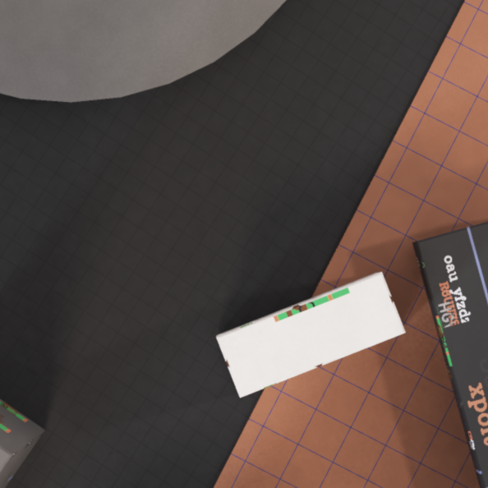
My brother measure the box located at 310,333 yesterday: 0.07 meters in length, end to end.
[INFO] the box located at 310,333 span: 0.07 meters
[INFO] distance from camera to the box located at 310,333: 1.73 meters
